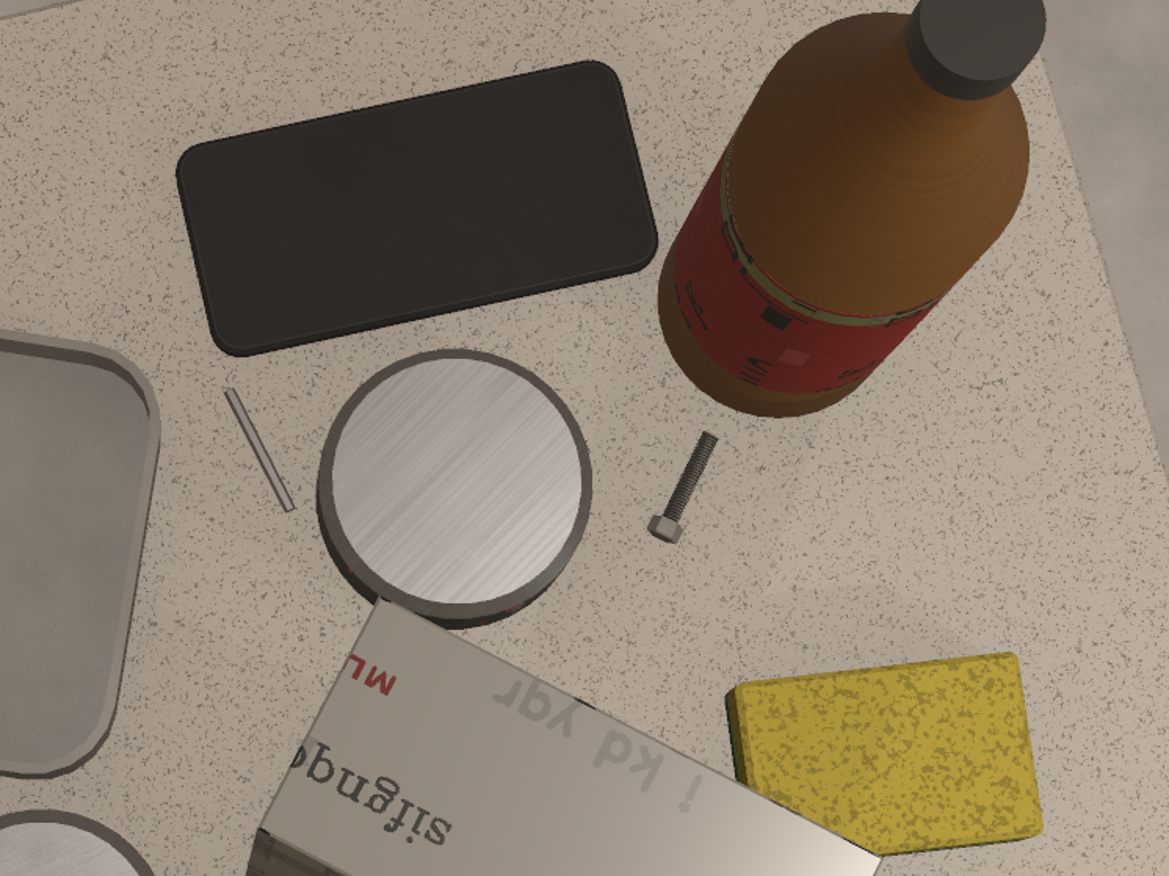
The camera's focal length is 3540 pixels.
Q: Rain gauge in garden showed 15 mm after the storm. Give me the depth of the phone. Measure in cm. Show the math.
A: Physical span ≈ 14.6 cm
Edge pixels: (193, 256), (638, 160)
Apparent span = √((638 - 193)² + (256 - 160)²) = 455 px
Distance from the camera = focal length · physical span / apparent span = 3540 · 14.6 / 455 = 113.6 cm
